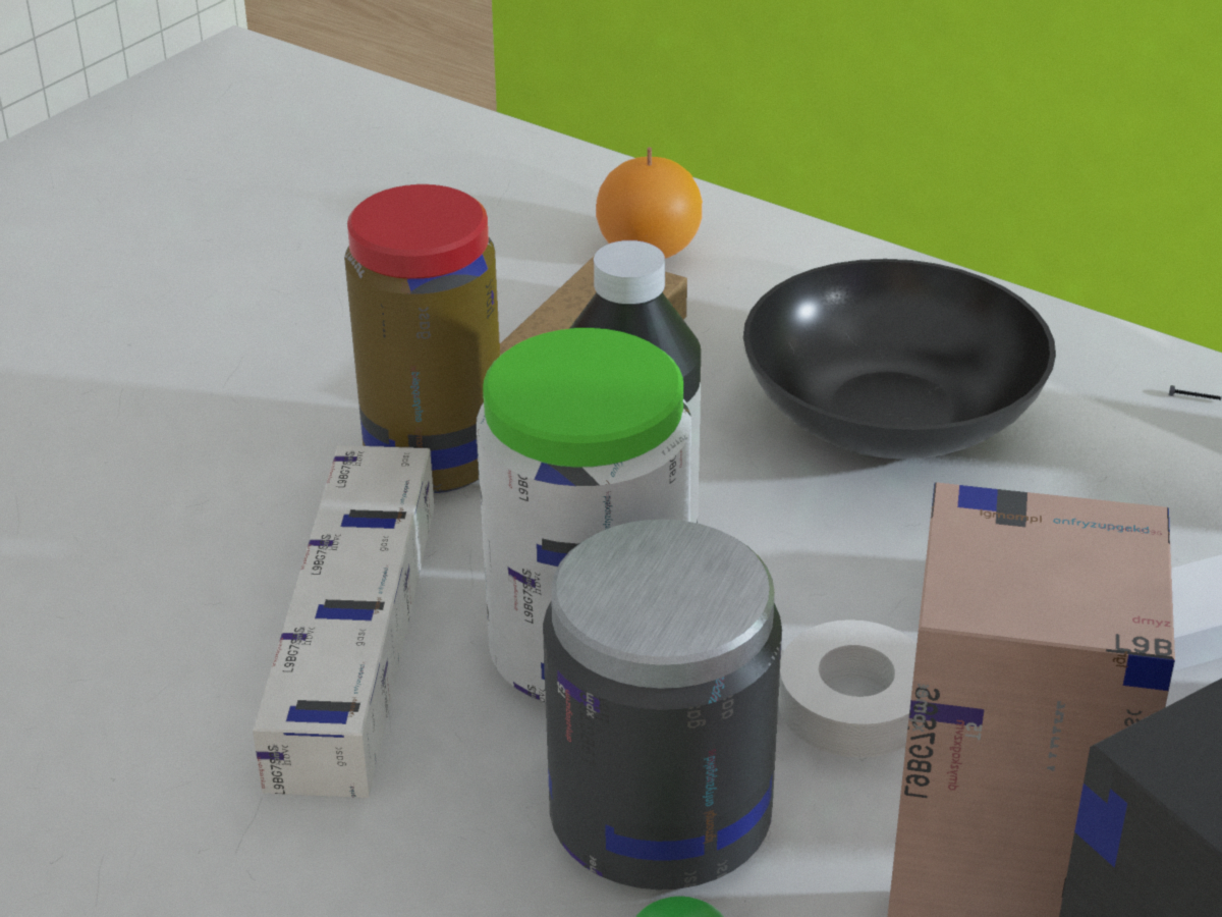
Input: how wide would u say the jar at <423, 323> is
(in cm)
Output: 6.7cm
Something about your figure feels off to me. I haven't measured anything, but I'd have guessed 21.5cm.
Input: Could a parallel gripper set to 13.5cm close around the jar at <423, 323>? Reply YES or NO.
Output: YES
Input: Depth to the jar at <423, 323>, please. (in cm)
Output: 92.5cm
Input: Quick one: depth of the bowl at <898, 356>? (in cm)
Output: 107.1cm
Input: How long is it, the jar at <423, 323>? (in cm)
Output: 12.5cm
